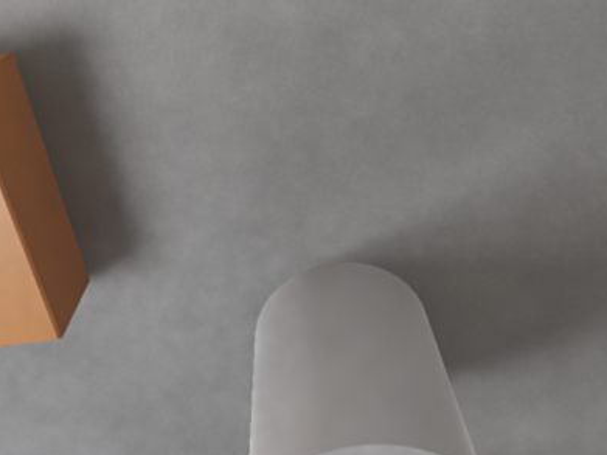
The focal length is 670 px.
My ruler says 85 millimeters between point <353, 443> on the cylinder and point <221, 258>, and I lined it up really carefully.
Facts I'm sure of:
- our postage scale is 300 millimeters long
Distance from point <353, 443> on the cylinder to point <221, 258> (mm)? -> 85
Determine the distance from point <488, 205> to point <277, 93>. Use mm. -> 71
